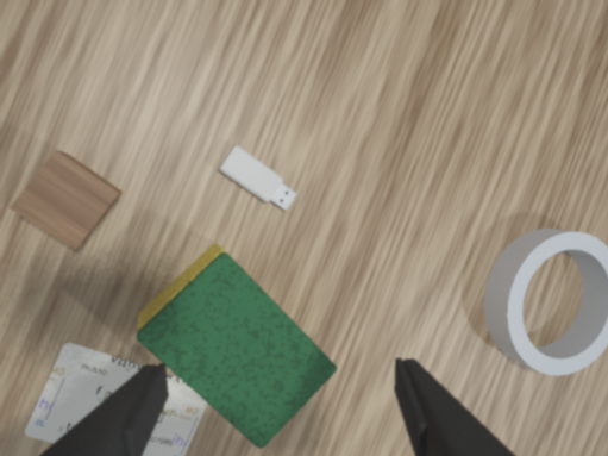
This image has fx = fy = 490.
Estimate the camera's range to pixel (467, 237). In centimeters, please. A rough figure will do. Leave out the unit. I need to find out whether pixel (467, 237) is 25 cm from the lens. 33
